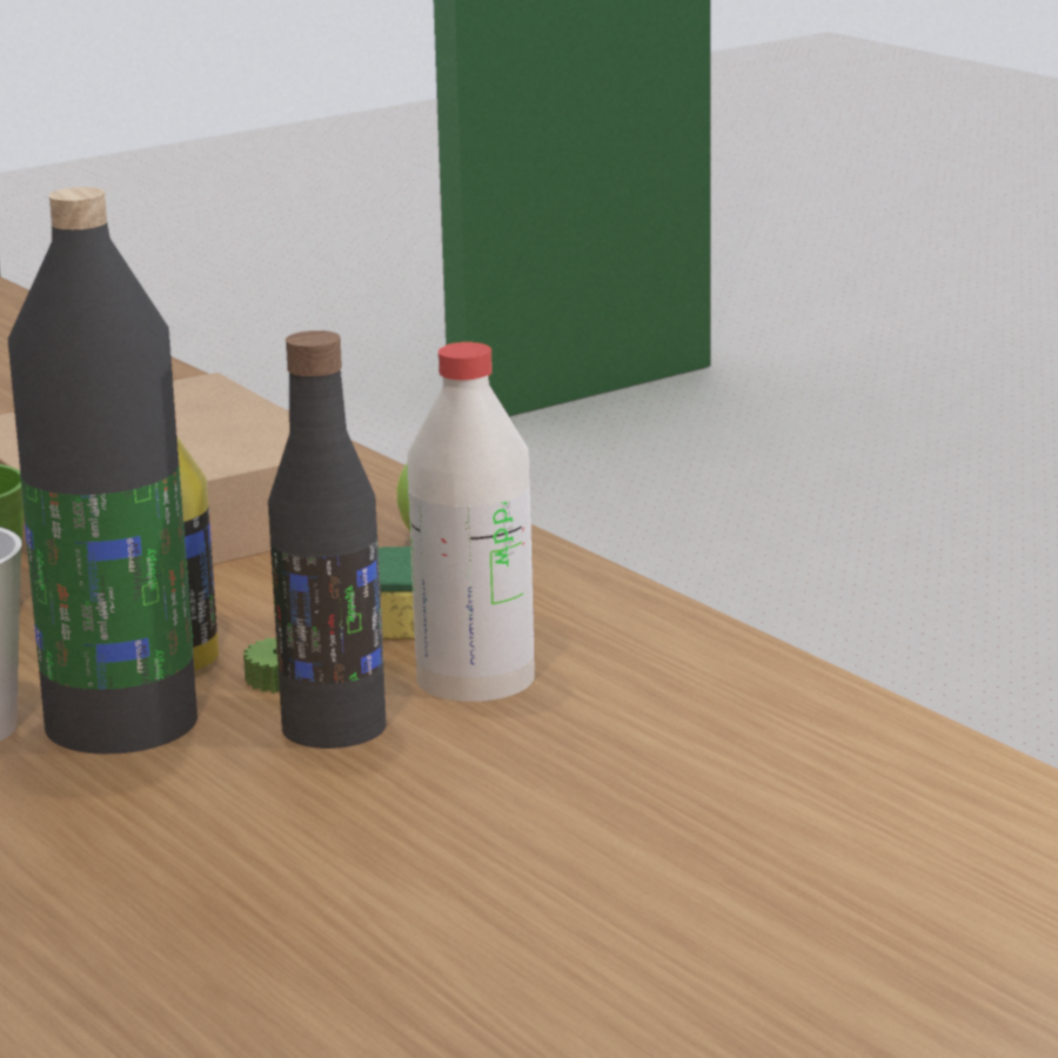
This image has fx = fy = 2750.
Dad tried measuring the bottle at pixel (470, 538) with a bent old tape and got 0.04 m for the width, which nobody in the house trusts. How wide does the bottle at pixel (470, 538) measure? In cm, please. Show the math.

Distance from the camera: about 157.9 cm
Edges: (410, 524), (529, 520)
Size in the image = sqrt((529 - 410)^2 + (524 - 520)^2) = 119 px
True size = distance from the camera * size in the image / focal length = 157.9 * 119 / 2750 = 6.8 cm
